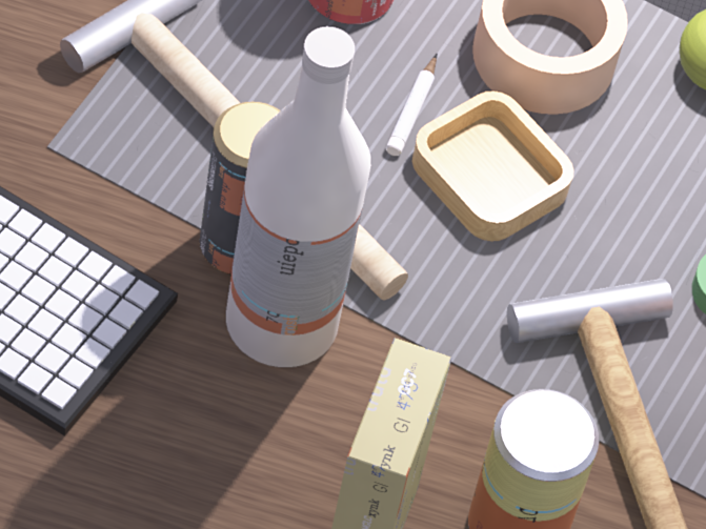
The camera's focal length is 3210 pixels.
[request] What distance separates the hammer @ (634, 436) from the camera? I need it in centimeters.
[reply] 211
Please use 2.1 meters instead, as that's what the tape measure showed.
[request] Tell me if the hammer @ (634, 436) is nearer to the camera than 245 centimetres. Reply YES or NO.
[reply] YES
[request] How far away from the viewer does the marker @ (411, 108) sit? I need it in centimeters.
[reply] 225
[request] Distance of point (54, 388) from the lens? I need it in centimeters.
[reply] 208
